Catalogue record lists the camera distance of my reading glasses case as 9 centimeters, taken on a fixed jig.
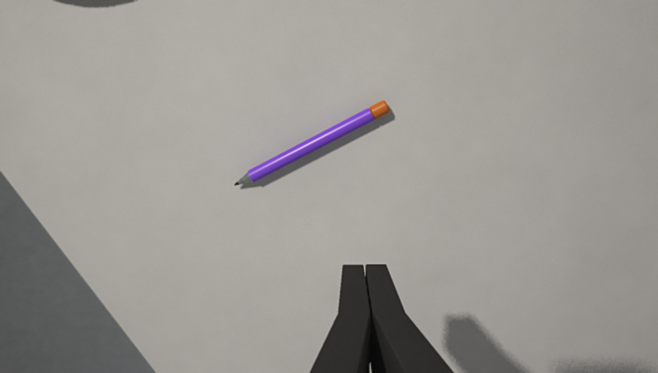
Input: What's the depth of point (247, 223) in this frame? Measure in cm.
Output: Somewhere near 24.9 centimeters.
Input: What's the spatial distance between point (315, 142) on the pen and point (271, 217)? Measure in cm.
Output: It's about 5.6 centimeters.
